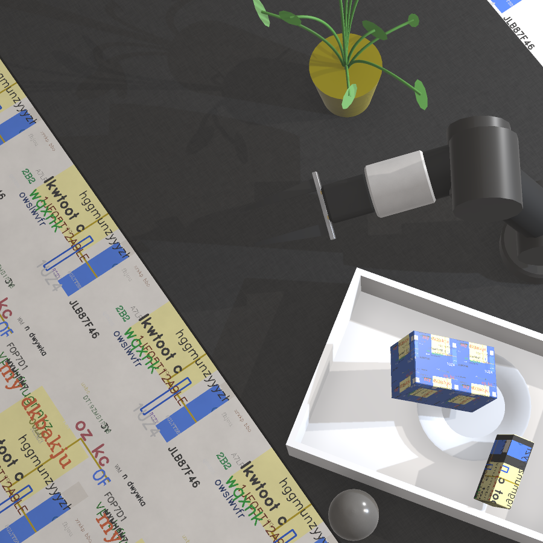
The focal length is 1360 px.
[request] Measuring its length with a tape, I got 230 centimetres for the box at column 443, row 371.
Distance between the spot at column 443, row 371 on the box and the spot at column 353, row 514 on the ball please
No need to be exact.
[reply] Approx. 22 centimetres
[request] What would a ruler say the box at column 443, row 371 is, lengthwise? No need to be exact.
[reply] 230 centimetres can't be right. It looks like about 14 centimetres.
